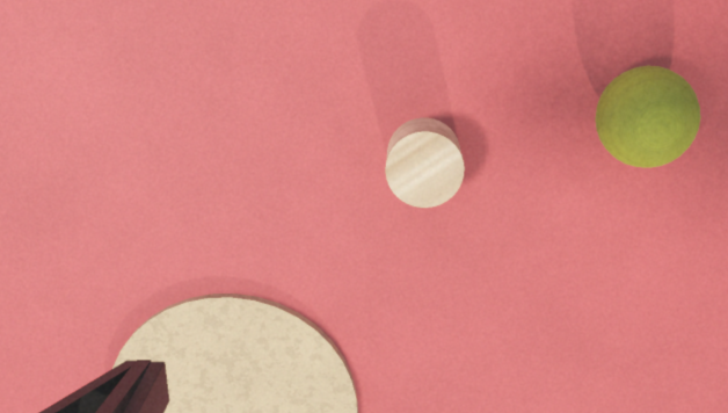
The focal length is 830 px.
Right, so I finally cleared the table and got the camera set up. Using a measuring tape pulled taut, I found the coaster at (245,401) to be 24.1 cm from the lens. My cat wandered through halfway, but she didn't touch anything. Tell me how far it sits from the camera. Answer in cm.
24.1 cm, as you mentioned.
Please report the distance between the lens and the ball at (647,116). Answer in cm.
18.8 cm.
